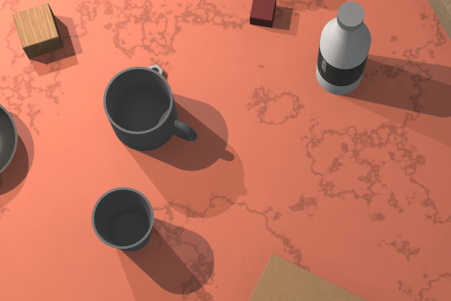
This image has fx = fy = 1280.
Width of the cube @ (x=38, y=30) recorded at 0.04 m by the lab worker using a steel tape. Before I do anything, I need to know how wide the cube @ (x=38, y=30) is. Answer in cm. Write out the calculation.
Actual size = 4.0 cm (your figure)
There's nothing to calculate: the width is 4.0 cm.
